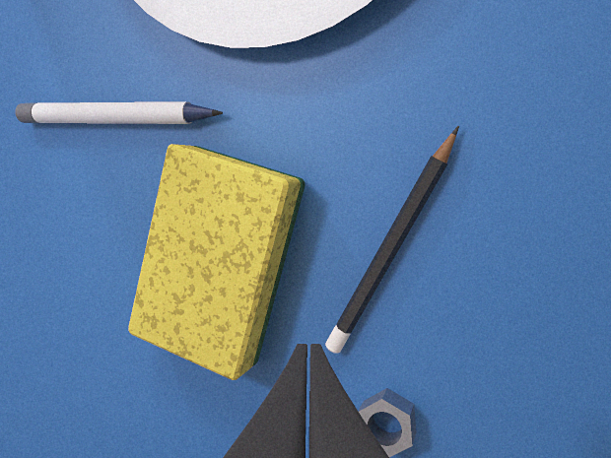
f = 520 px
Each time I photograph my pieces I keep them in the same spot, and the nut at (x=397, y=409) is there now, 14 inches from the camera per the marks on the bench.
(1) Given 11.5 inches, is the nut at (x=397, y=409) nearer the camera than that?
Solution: Nope
